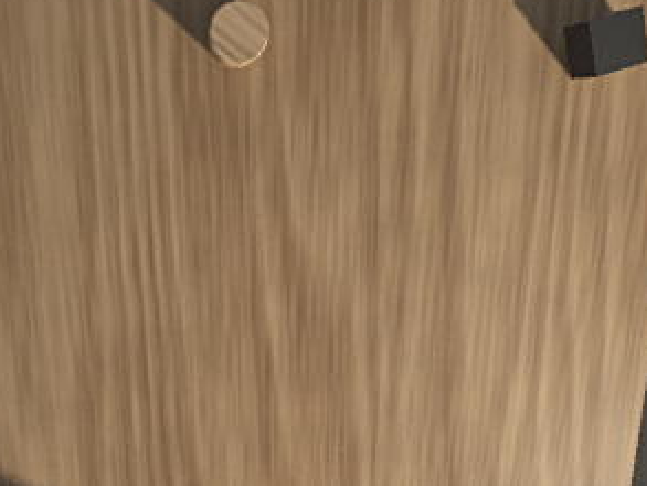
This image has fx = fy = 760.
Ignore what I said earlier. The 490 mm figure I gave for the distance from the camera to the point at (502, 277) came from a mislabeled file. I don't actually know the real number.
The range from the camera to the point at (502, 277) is 443 mm.
